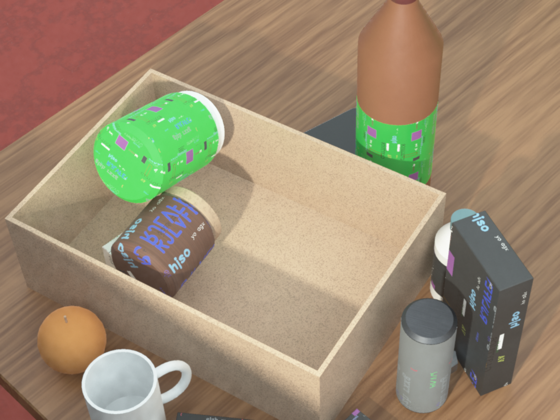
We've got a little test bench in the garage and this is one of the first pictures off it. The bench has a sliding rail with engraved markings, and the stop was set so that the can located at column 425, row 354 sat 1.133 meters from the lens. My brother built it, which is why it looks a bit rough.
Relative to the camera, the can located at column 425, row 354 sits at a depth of 1.133 meters.
